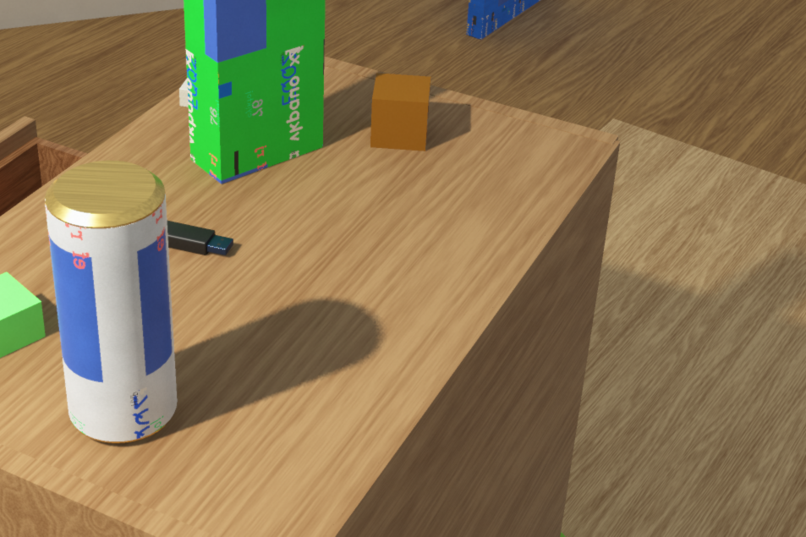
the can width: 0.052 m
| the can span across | 0.052 m. |
